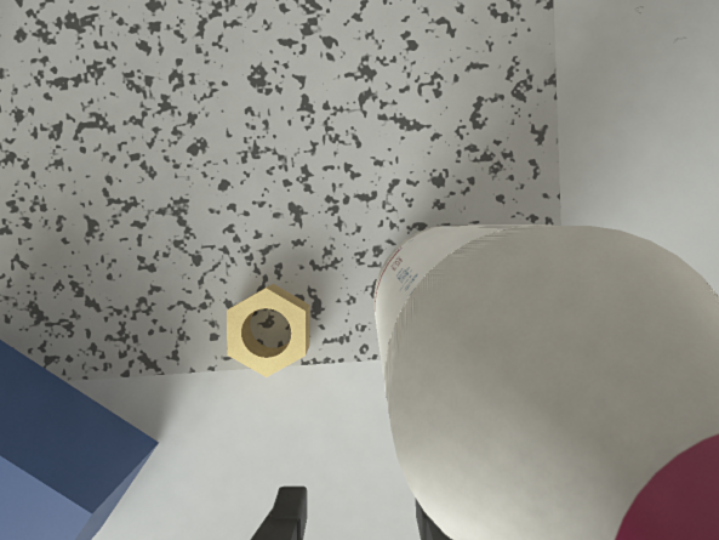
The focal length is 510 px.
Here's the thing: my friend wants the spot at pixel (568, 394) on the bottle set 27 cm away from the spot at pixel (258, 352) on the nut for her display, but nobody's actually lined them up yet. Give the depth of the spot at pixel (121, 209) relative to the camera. The camera is separated from the spot at pixel (121, 209) by 22.2 cm.
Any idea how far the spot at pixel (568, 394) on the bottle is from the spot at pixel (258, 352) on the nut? Going straight from the spot at pixel (568, 394) on the bottle to the spot at pixel (258, 352) on the nut covers 16.8 cm.
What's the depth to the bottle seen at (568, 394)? The camera sees the bottle seen at (568, 394) at a depth of 6.2 cm.
